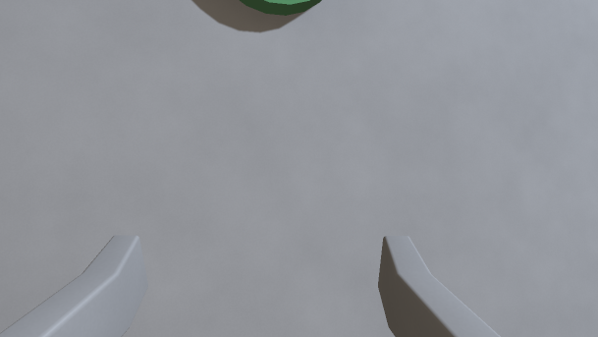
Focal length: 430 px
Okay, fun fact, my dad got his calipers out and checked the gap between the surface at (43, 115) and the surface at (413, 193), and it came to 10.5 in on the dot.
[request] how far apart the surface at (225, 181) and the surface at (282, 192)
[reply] 1.6 in.
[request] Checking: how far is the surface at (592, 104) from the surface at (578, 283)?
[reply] 6.4 in.
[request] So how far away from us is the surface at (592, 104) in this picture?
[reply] 15.5 in.
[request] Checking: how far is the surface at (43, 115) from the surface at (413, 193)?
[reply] 10.5 in.
